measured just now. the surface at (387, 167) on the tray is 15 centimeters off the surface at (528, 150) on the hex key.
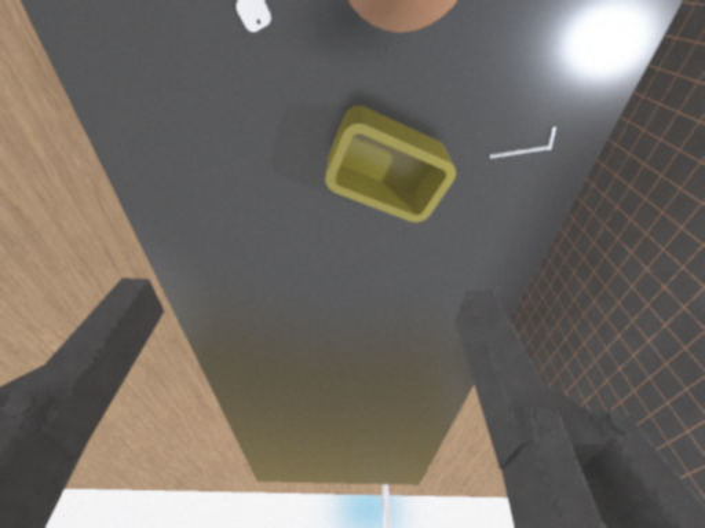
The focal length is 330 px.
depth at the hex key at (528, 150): 35.7 centimeters
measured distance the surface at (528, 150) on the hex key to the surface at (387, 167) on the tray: 15 centimeters
